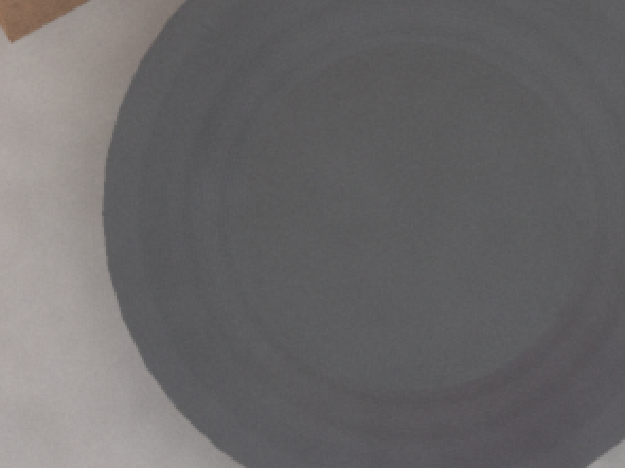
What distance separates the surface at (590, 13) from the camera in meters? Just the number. 1.57
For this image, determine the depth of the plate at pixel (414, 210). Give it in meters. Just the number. 1.57
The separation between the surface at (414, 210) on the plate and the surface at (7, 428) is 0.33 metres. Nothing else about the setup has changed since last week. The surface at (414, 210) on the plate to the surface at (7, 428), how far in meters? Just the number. 0.33
